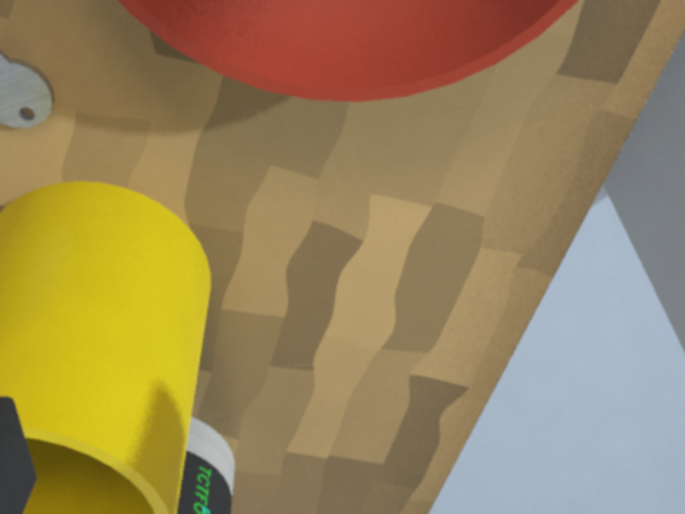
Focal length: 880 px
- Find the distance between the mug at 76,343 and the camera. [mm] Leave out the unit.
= 199
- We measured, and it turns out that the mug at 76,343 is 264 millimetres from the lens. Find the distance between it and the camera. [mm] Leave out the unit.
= 264
